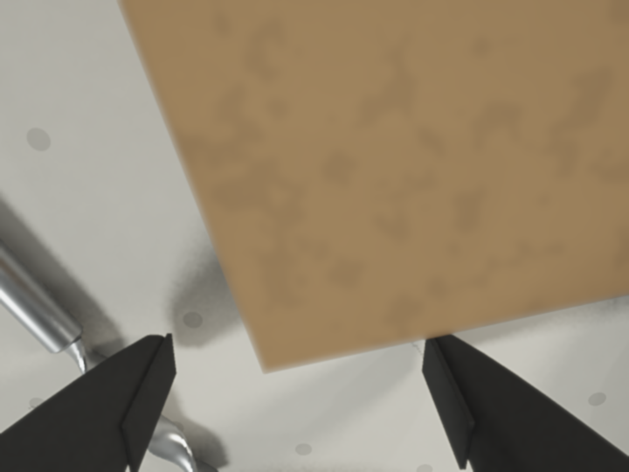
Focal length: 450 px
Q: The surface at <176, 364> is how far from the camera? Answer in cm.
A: 11.8
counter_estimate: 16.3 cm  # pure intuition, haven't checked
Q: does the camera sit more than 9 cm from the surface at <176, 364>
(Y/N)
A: Y.
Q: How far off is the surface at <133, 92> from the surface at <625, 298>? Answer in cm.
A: 12.3
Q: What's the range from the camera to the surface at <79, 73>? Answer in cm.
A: 8.9
